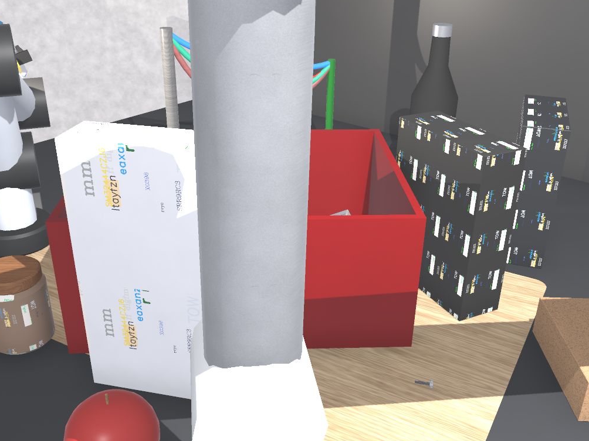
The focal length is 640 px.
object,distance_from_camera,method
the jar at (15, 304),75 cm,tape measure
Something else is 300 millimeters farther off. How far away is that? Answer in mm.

1050

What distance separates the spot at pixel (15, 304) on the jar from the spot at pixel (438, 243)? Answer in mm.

541

